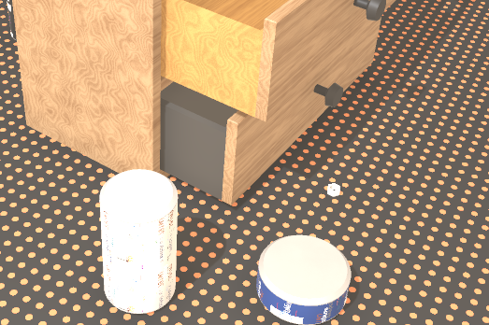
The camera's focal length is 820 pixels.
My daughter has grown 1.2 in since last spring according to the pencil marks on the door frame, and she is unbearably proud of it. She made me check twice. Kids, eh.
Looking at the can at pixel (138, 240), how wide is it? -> 2.5 in
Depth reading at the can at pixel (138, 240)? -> Roughly 26.8 in from the viewpoint.
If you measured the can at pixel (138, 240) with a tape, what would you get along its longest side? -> Around 5.2 in long.
